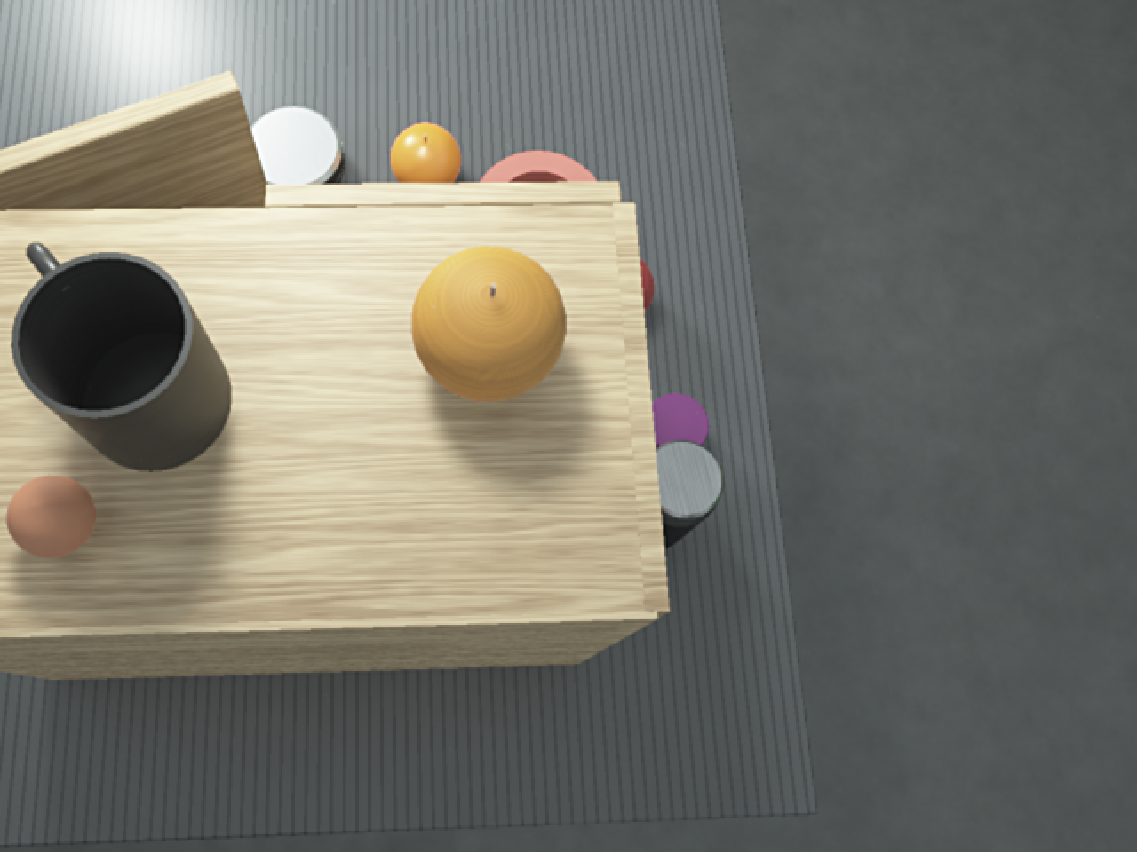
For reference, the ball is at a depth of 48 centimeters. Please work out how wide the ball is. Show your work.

Distance from the camera = 48.0 cm (as stated)
Edge pixels: (20, 547), (80, 487)
Size in pixels = sqrt((80 - 20)**2 + (547 - 487)**2) = 85 px
Focal length ~ 1030 px
True size = distance from the camera * size in pixels / focal length = 48.0 * 85 / 1030 = 4.0 cm
